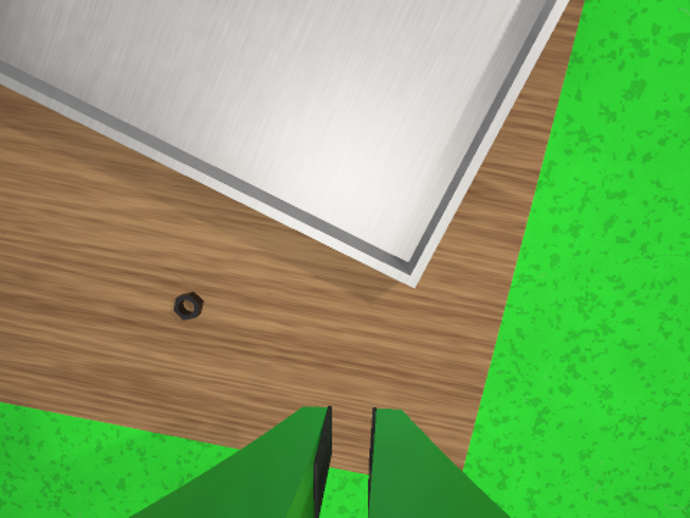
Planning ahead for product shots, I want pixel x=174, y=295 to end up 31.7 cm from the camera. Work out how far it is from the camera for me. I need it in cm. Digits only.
27
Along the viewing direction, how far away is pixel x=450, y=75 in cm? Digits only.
23
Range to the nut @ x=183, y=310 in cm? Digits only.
26.8
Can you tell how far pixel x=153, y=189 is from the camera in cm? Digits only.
25.9
